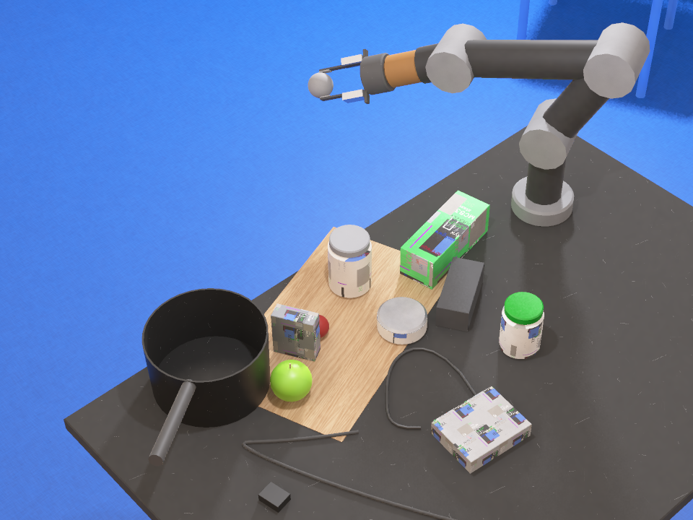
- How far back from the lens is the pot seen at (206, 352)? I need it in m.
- 2.17 m
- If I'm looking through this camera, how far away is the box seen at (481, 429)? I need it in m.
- 2.02 m
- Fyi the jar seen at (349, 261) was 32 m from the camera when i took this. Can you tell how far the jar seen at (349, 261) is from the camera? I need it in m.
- I think there's been a mix-up: it looks like 2.19 m, not 32 m.
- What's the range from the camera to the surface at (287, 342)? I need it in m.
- 2.15 m
